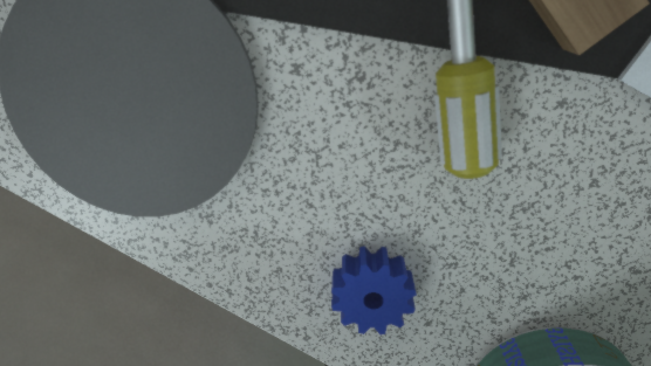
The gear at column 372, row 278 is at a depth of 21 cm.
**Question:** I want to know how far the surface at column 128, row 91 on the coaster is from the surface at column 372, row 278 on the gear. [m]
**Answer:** 0.123

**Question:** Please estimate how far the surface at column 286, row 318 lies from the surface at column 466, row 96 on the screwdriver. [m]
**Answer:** 0.133

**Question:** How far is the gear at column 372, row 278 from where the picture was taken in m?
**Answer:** 0.21

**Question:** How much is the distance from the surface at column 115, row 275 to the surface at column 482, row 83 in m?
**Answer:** 0.563

